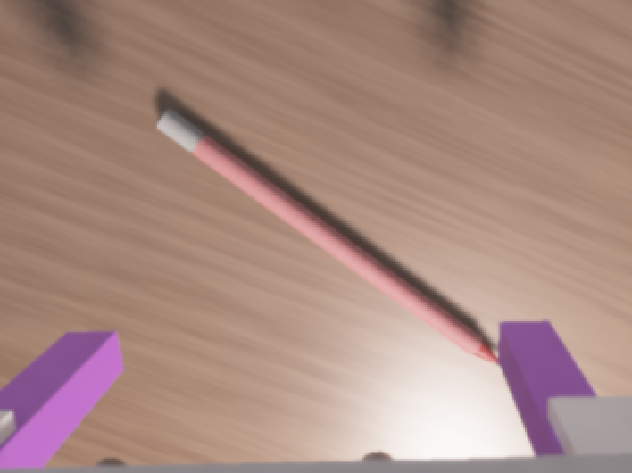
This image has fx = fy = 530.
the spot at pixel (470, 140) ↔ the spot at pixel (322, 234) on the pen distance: 0.058 m
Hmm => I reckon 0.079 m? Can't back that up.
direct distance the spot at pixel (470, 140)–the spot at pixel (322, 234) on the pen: 0.058 m
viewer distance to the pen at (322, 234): 0.176 m
